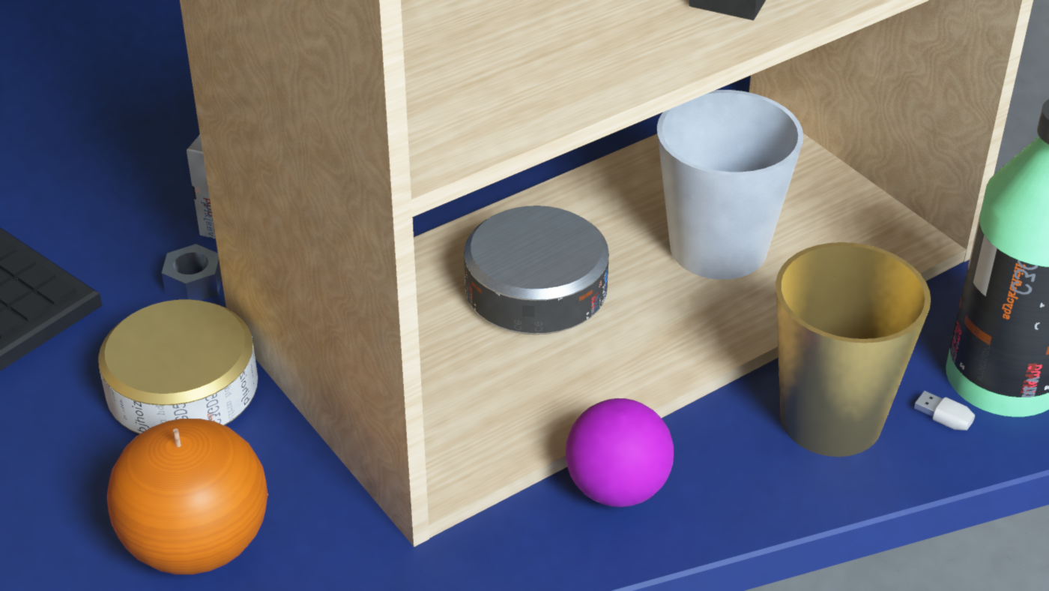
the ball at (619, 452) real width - 6 cm.
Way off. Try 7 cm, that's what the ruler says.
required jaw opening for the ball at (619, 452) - 7 cm.
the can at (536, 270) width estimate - 10 cm.
